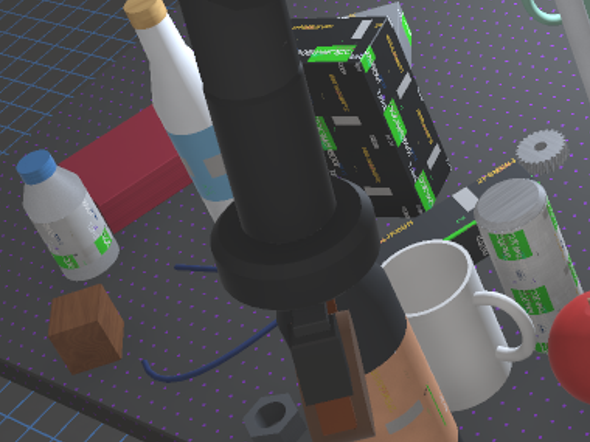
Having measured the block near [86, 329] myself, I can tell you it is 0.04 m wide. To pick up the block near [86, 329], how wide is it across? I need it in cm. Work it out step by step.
True size = 4.0 cm (your figure)
Answer: 4.0 cm
